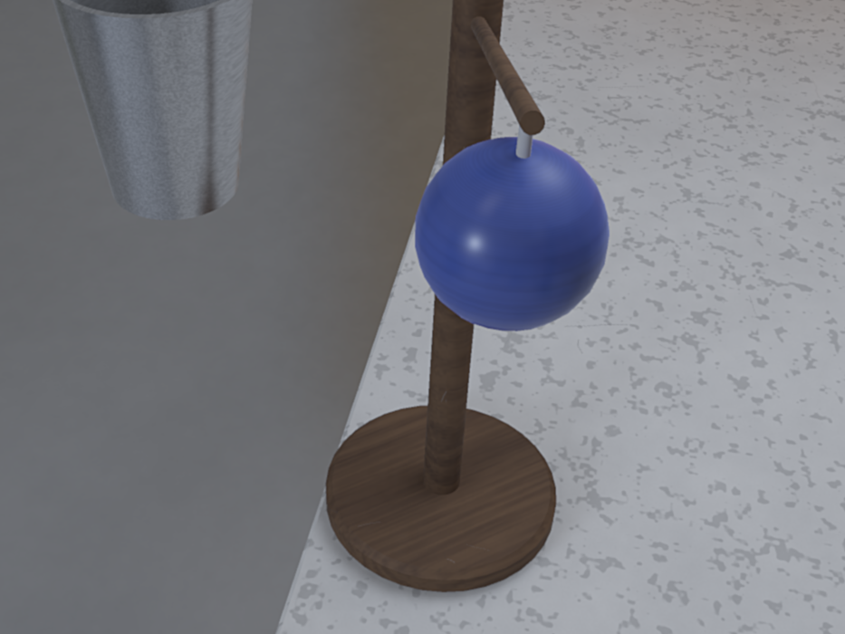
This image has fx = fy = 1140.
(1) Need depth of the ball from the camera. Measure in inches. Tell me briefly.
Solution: Around 9.1 in.
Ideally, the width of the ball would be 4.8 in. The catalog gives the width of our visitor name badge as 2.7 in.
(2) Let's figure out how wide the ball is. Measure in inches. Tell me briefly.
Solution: About 1.6 in across.
